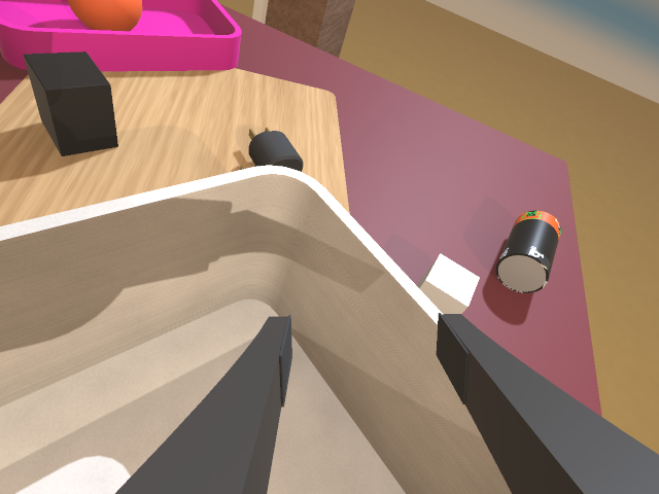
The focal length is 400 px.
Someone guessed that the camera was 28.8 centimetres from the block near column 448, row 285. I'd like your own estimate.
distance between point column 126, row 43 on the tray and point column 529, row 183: 37.5 centimetres
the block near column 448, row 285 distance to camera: 23 centimetres
